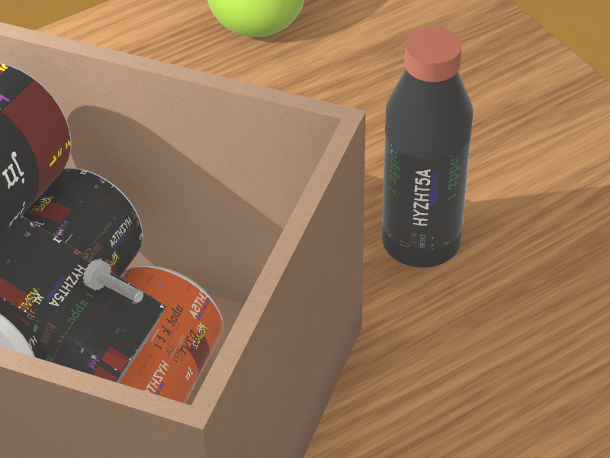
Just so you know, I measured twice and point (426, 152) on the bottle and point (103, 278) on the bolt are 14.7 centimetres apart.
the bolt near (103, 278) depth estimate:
50.9 centimetres
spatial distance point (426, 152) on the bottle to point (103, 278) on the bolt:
14.7 centimetres
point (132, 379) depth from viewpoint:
53.3 centimetres
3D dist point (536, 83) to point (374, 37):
8.7 centimetres
